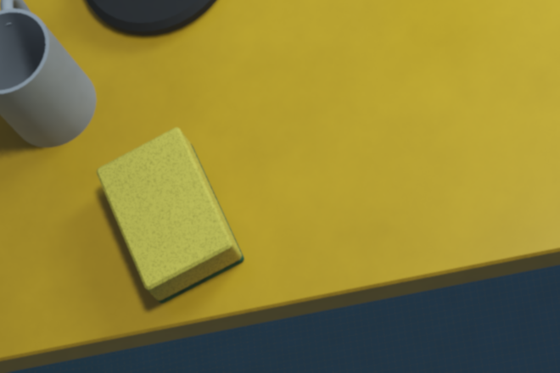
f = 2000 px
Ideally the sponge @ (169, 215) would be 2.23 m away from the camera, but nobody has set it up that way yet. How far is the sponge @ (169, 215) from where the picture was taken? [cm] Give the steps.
Actual span ≈ 7.5 cm
Edge pixels: (124, 236), (215, 194)
Span in pixels = √((215 − 124)² + (236 − 194)²) = 100 px
Distance = focal length × actual span / span in pixels = 2000 × 7.5 / 100 = 150.0 cm
